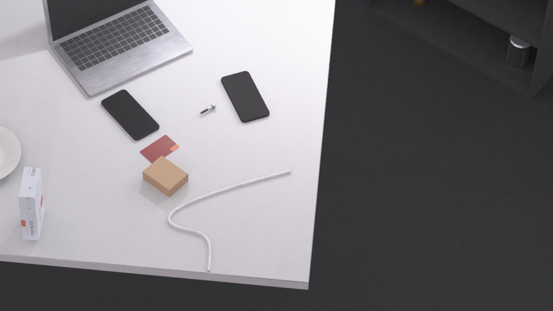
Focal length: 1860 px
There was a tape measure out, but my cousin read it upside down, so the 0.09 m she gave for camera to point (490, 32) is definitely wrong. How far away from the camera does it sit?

6.1 m.

